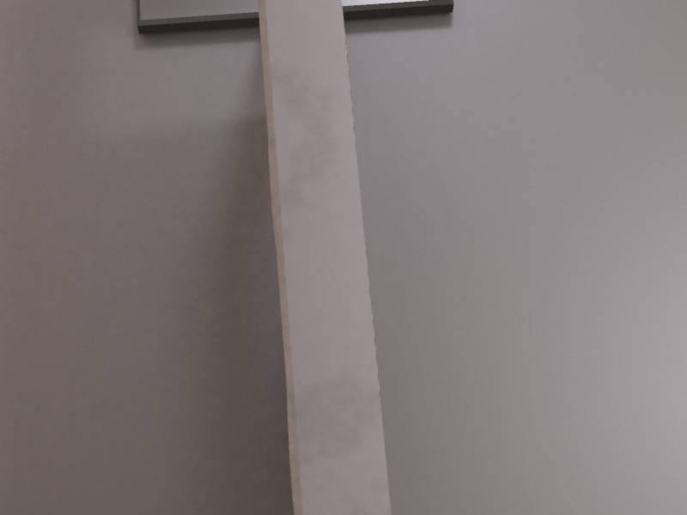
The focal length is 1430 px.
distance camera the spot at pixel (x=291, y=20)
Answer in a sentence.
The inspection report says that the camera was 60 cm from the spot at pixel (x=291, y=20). The camera is 60 cm from the spot at pixel (x=291, y=20).
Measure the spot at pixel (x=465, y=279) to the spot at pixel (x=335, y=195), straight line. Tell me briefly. Straight line: 21.6 cm.
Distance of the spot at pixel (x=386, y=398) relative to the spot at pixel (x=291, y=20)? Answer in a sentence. I get 23.1 cm.
